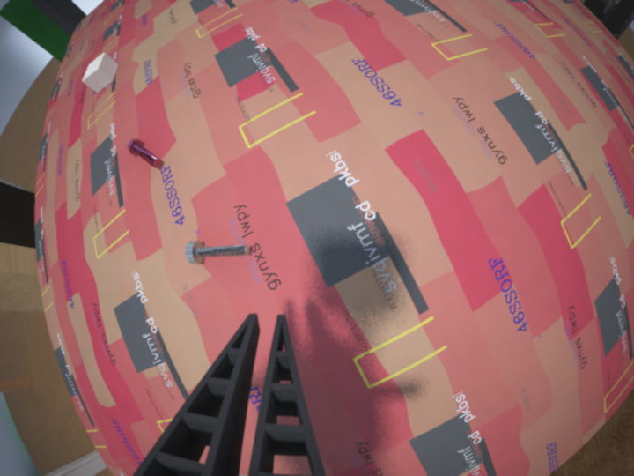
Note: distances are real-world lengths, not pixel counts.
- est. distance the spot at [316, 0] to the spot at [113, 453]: 50 cm
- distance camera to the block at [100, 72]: 19 cm
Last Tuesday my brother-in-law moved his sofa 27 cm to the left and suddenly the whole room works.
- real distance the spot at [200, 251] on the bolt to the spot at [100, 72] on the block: 28 cm
